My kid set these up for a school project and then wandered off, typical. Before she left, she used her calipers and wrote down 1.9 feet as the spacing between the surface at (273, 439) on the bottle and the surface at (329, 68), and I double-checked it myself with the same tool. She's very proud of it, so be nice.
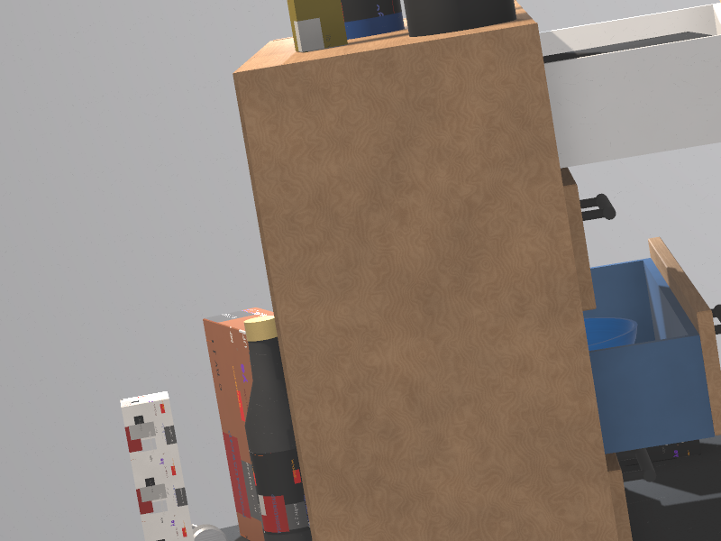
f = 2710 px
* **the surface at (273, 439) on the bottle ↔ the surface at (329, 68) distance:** 1.9 feet
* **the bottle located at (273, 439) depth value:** 10 feet
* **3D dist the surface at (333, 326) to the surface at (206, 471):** 19.3 feet
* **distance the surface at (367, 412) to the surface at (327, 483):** 0.3 feet
